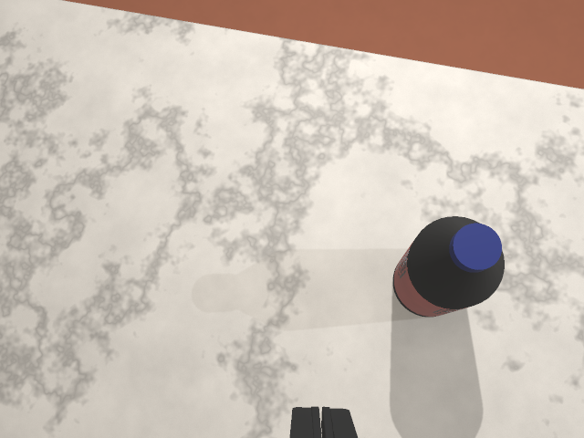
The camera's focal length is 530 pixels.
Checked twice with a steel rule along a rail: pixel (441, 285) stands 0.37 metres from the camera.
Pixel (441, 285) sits 0.37 metres from the camera.
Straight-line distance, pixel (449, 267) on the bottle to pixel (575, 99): 0.32 metres.
